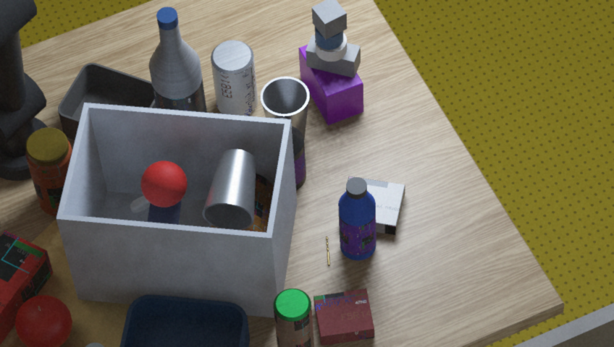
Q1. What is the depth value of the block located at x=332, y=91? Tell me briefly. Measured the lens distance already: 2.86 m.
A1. Using the given value, 2.86 m.

